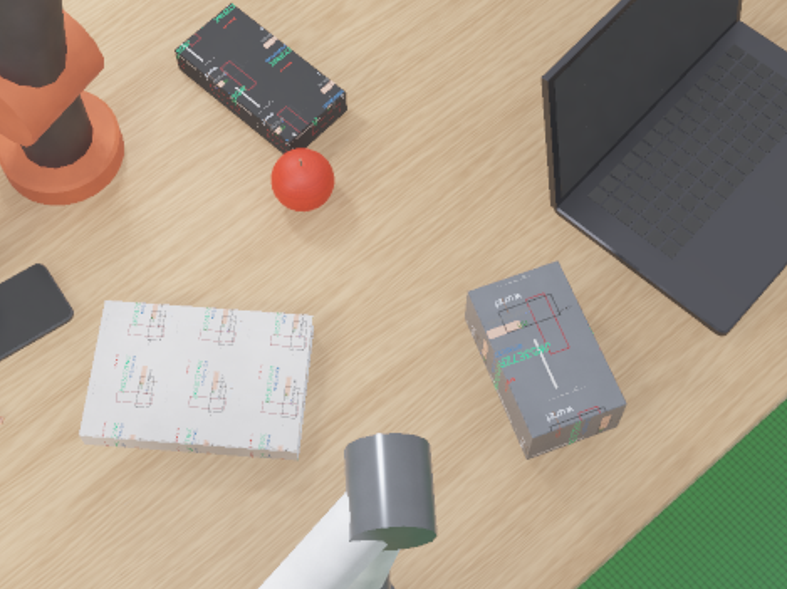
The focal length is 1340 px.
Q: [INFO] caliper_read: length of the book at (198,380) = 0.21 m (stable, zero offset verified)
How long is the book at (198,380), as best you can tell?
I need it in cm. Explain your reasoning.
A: Real size = 21.0 cm (your figure)
No estimate is needed, so the answer is 21.0 cm.
